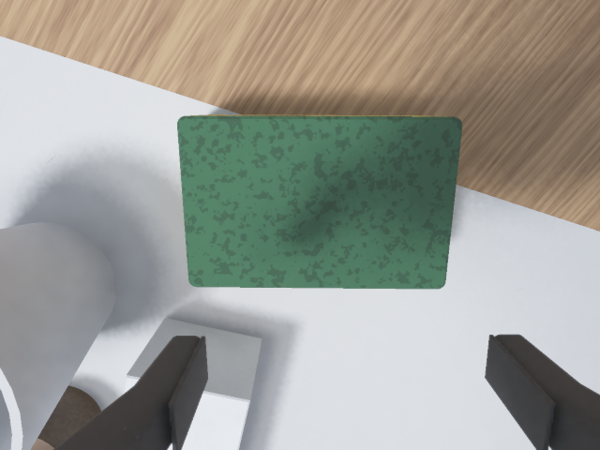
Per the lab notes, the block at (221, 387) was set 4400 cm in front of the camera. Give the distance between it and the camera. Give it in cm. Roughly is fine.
I think there's been a mix-up: it looks like 17 cm, not 4400 cm.

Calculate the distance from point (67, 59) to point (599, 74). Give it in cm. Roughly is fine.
roughly 22 cm

